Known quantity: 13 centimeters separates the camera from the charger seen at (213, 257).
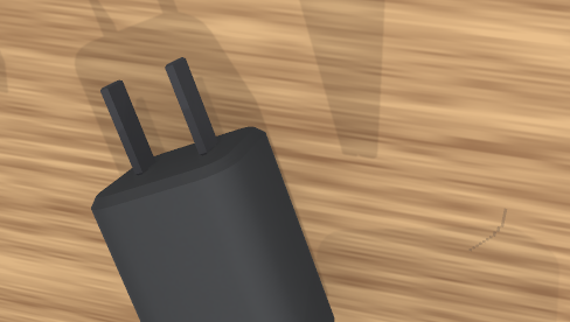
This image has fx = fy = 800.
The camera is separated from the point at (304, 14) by 14.4 centimeters.
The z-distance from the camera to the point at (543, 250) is 14.7 centimeters.
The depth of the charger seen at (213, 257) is 13 centimeters.
